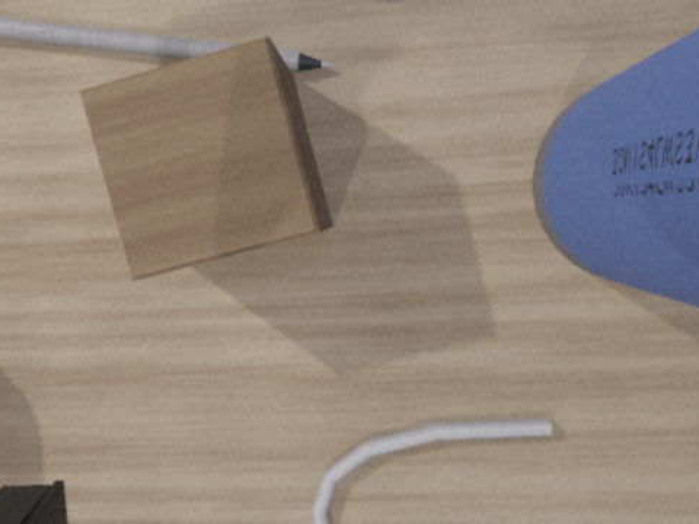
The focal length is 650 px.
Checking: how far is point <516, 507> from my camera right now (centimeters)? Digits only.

22.9

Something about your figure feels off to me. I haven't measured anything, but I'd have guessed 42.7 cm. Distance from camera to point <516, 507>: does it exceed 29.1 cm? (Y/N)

N.

